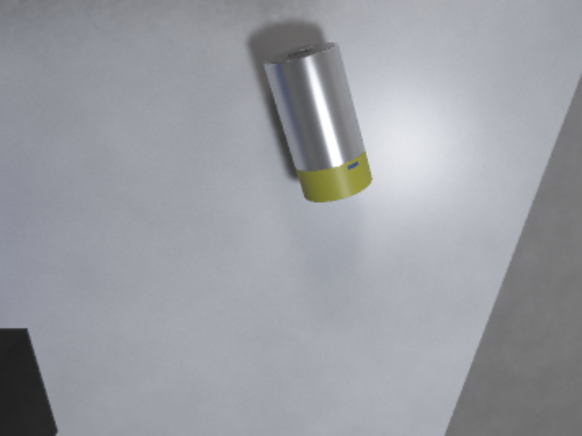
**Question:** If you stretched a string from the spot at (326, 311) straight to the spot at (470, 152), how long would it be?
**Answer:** 8.9 cm

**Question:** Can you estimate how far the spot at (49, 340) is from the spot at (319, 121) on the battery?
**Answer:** 14 cm

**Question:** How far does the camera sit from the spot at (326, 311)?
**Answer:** 25.1 cm

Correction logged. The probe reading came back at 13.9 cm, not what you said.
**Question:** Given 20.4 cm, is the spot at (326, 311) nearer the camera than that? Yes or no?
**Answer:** Yes

